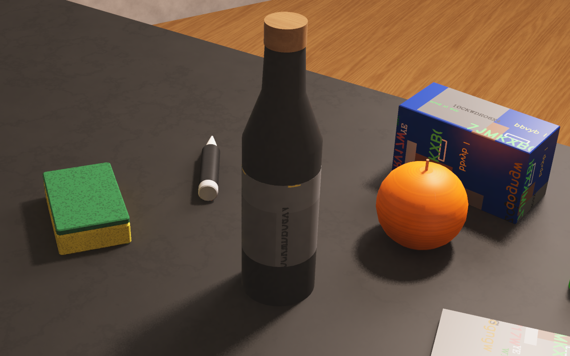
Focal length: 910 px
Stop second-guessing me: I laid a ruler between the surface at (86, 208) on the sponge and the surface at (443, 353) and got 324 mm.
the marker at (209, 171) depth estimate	852 mm.
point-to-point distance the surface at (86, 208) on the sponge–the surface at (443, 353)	324 mm.
